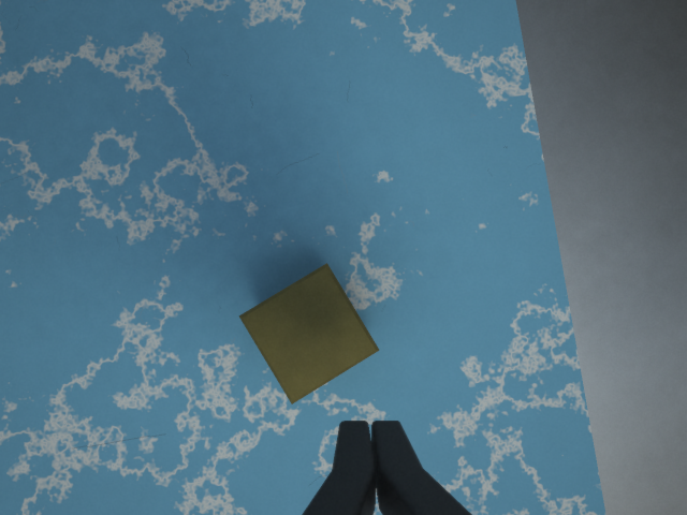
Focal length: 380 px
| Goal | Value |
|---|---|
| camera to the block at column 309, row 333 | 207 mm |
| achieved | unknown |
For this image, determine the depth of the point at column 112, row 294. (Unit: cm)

Depth: 19 cm.

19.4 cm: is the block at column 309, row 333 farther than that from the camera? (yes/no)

No.

